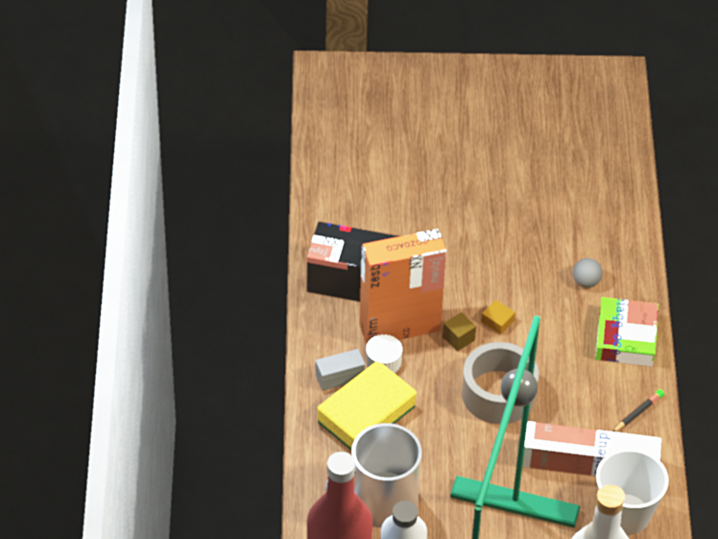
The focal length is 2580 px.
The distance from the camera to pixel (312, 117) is 3.63 m.
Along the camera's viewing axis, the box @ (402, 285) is 3.3 m out.
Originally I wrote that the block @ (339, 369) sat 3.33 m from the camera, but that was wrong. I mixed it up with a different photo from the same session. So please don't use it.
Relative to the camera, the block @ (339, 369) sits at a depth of 3.31 m.
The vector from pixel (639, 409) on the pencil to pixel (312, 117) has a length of 0.67 m.
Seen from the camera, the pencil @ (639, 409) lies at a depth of 3.31 m.
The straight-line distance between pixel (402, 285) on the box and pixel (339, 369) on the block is 0.14 m.
